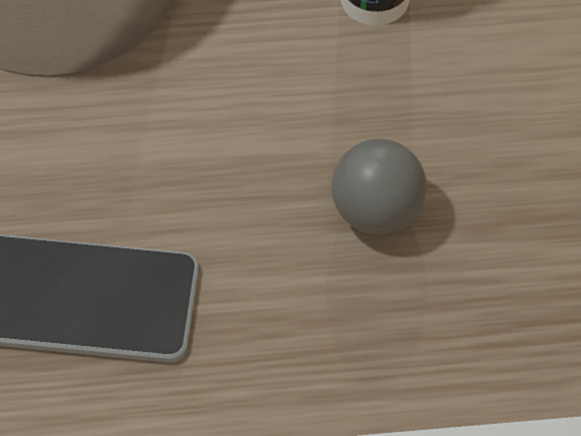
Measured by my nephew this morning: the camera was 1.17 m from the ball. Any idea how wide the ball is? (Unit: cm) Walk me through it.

Distance from the camera ≈ 117.0 cm, as given
Edges: (331, 186), (426, 186)
Apparent size = 426 − 331 = 95 px
Focal length ≈ 2210 px
True size = distance from the camera × apparent size / focal length = 117.0 × 95 / 2210 = 5.0 cm
